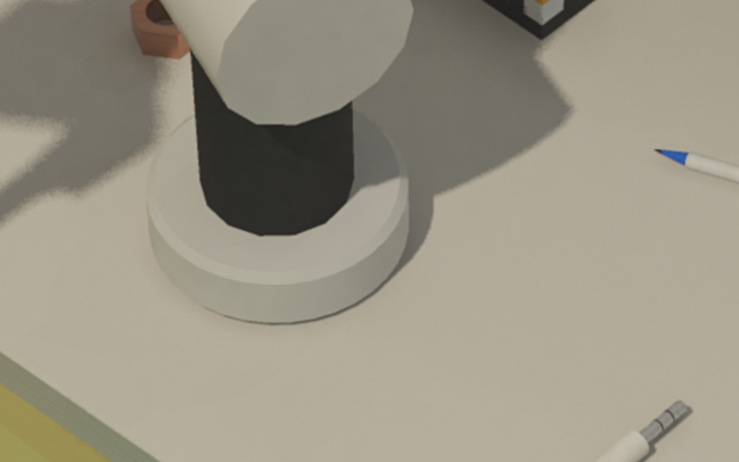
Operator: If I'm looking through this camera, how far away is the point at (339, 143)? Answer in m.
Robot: About 1.71 m.
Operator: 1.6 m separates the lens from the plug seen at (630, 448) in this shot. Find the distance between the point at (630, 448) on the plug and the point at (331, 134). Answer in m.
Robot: About 0.19 m.
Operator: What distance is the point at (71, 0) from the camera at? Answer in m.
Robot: About 1.8 m.
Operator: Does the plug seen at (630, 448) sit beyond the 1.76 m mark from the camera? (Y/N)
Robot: N.
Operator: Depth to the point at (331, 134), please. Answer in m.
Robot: About 1.62 m.
